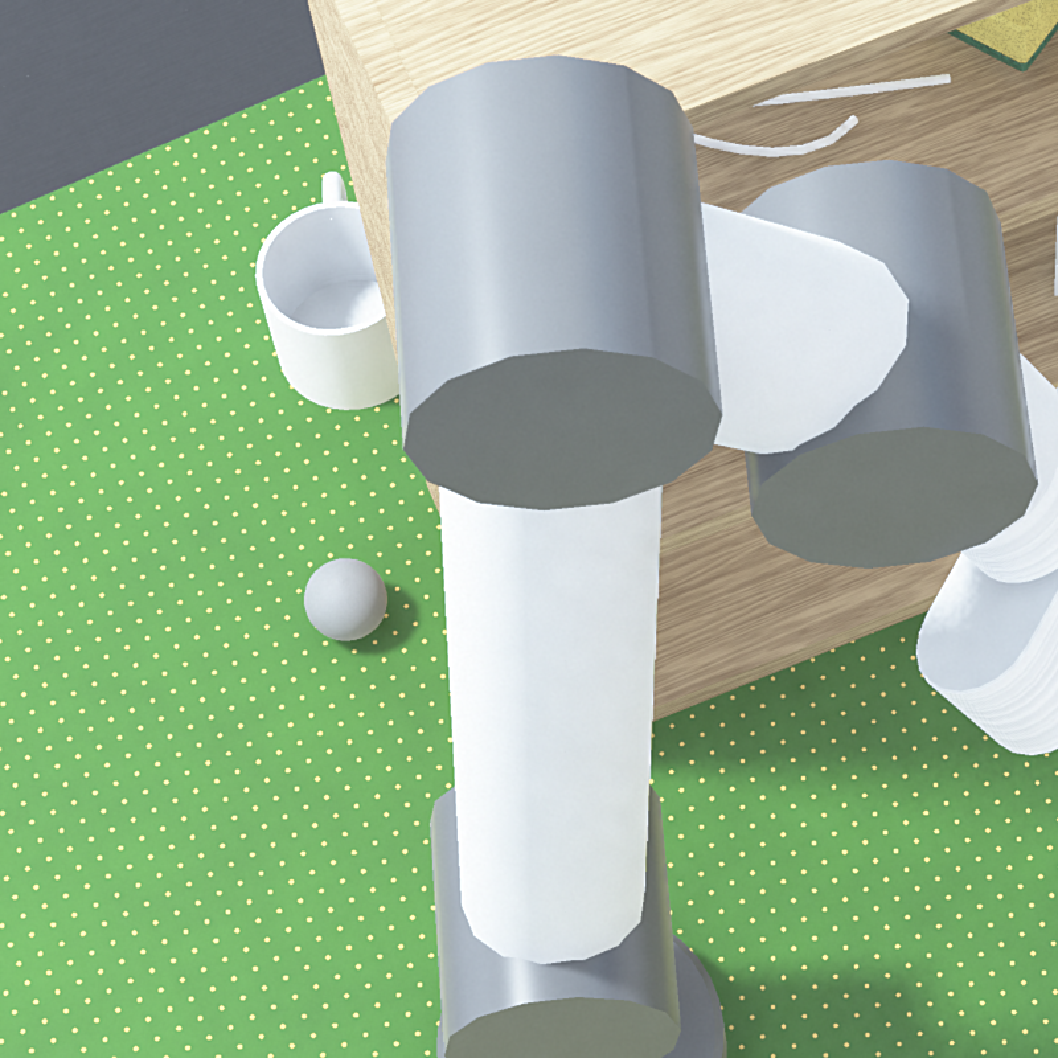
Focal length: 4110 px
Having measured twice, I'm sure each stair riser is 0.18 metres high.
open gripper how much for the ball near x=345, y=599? Around 0.04 metres, I'd say.
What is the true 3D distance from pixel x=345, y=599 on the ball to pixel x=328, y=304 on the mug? I get 0.2 metres.
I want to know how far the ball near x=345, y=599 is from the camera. I'd say 2.11 metres.
